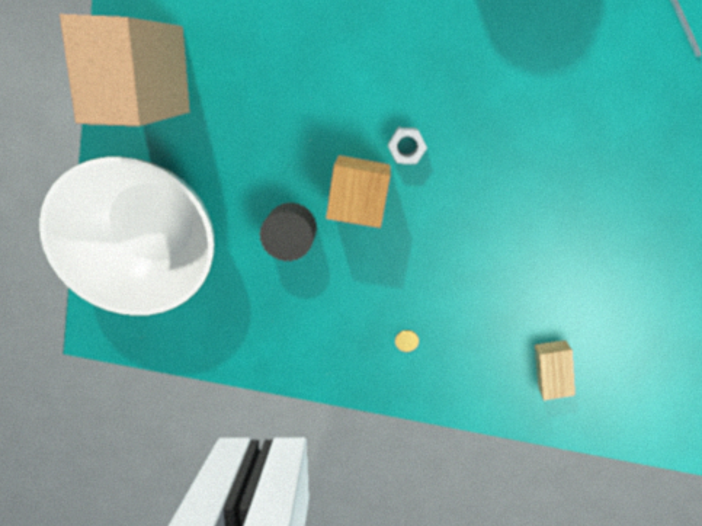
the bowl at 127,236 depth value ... 447mm
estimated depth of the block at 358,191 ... 382mm
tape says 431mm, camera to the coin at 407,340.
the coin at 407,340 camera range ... 431mm
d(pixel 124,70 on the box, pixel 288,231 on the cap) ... 142mm
